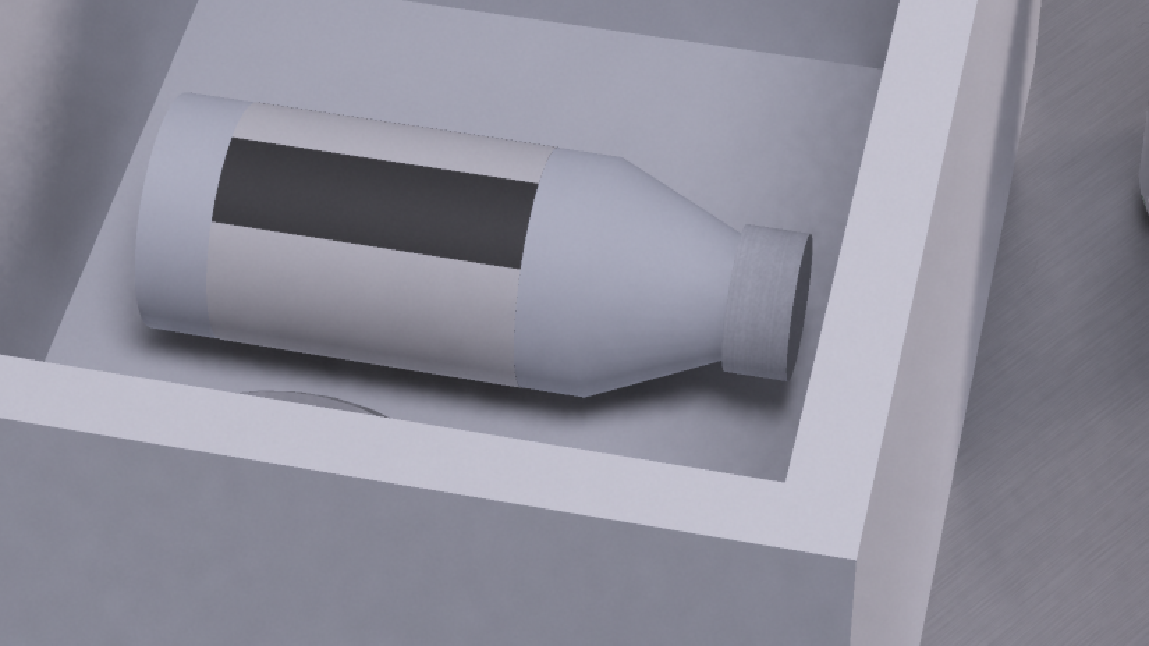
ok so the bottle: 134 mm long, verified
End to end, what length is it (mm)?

134

